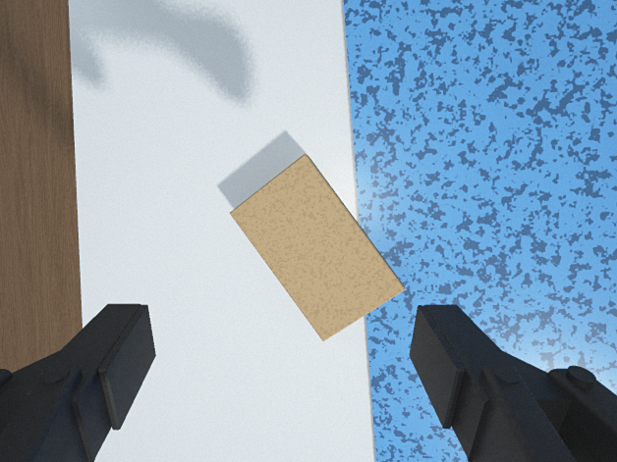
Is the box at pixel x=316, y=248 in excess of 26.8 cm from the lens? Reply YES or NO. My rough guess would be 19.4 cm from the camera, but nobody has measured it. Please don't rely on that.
NO
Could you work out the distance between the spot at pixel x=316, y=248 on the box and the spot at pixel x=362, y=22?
14.1 cm
